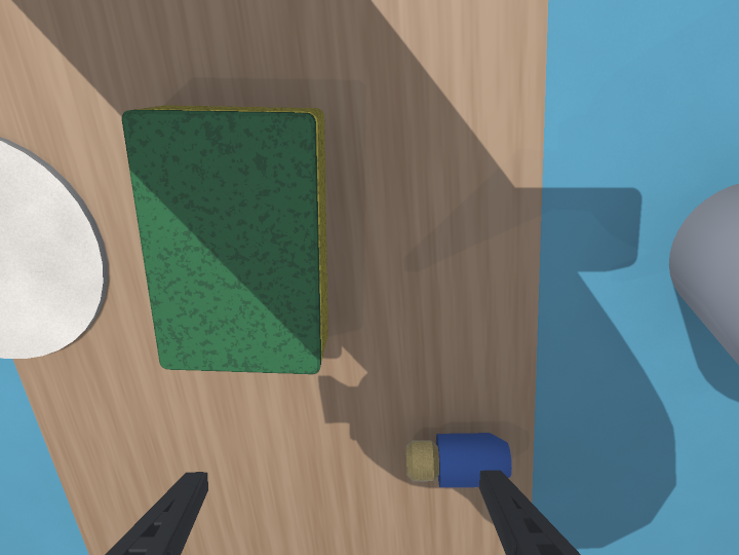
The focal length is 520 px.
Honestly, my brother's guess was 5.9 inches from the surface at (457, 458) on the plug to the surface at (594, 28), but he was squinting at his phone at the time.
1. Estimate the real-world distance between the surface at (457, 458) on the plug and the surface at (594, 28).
around 6.7 inches
